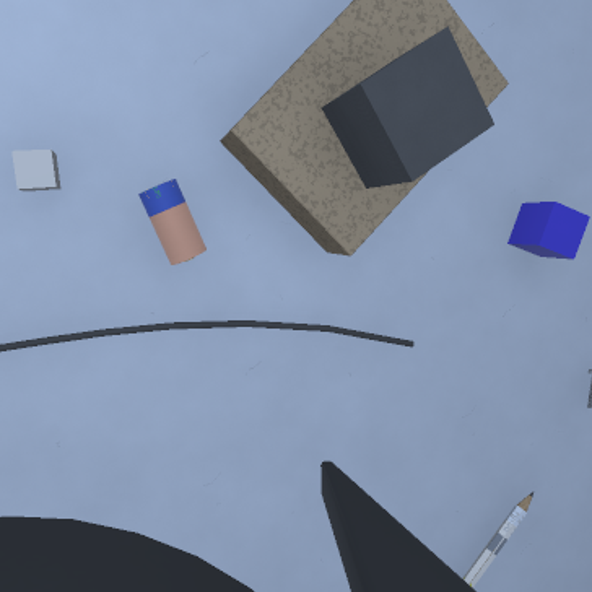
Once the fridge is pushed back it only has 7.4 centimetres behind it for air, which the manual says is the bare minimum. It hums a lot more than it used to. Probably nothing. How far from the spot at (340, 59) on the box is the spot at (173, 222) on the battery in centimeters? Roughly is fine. 14
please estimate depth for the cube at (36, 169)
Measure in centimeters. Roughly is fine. 30
